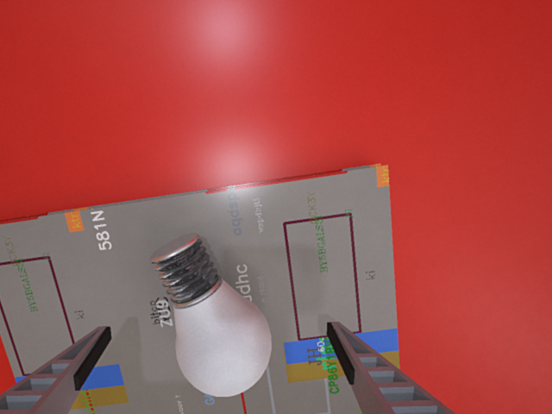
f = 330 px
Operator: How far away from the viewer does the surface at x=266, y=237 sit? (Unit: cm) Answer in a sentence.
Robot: The z-distance from the camera to the surface at x=266, y=237 is 17.7 cm.
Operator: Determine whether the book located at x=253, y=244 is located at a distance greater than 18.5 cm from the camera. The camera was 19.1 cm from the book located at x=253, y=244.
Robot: Yes
